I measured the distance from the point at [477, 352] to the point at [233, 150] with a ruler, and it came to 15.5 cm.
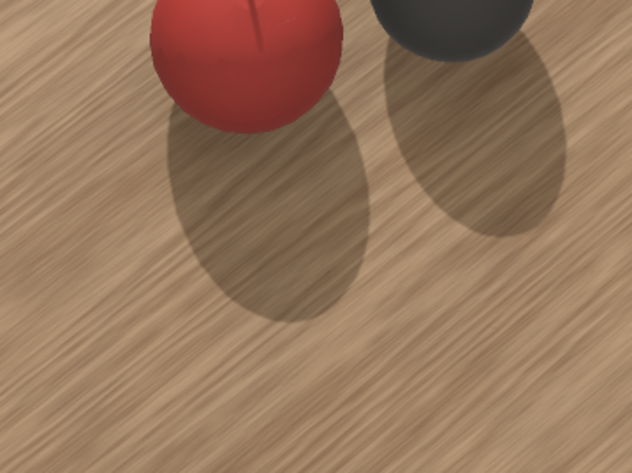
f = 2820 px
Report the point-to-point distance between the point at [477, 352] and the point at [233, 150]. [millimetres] I get 155 mm.
